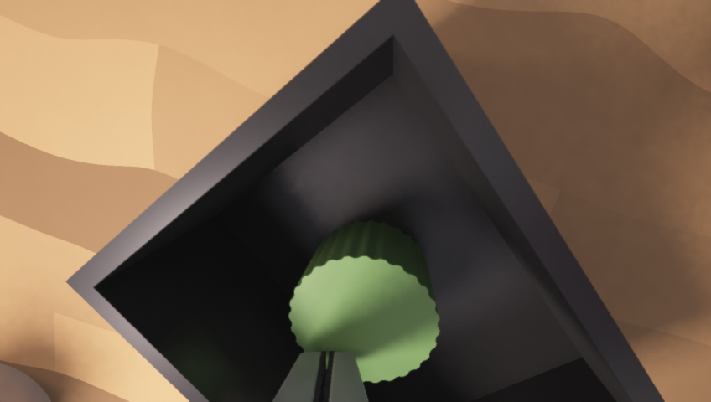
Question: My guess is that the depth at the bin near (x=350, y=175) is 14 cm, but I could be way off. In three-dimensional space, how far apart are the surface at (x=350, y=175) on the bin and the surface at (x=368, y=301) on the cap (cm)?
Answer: Approx. 4.7 cm.

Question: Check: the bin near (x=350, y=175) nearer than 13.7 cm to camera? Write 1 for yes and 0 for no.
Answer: 1

